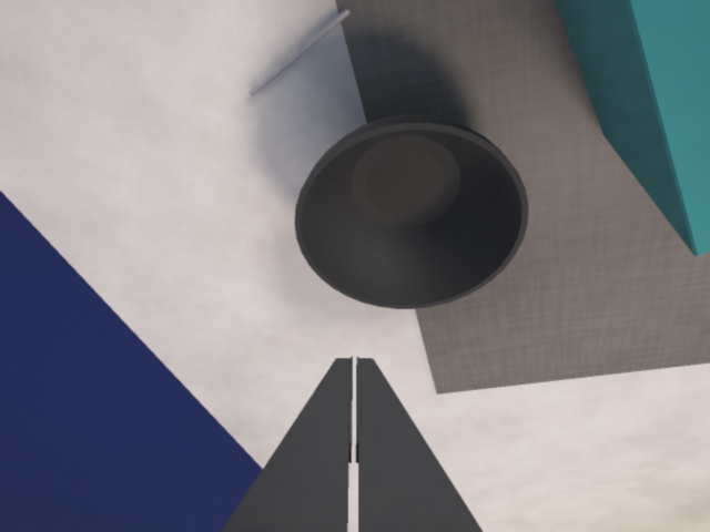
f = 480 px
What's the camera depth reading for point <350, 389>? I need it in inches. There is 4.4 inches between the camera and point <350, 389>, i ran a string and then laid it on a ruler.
4.4 inches
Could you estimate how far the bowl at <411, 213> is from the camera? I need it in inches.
9.4 inches
